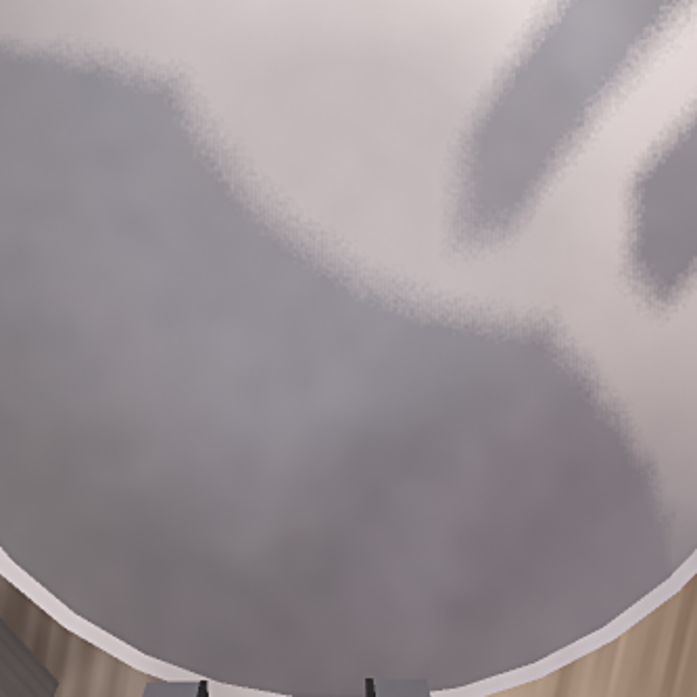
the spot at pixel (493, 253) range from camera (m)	0.196
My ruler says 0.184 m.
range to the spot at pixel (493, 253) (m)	0.184
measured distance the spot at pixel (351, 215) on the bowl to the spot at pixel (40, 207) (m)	0.056
